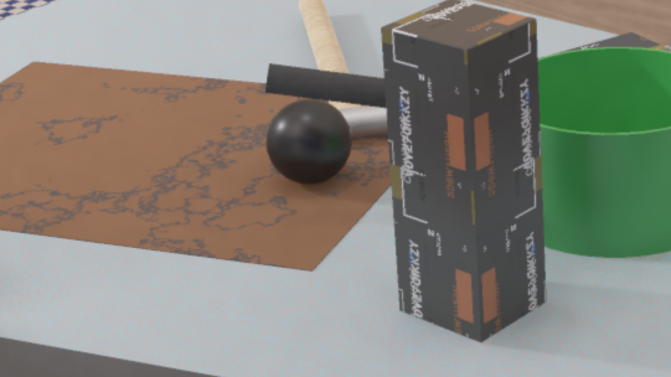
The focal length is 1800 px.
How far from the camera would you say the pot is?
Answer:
About 123.5 cm.
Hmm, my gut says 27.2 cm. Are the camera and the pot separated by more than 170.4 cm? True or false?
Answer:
False.
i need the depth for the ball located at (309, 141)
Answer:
About 135.8 cm.
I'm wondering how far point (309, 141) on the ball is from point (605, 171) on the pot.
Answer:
About 24.8 cm.
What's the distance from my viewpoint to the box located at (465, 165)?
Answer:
About 111.7 cm.
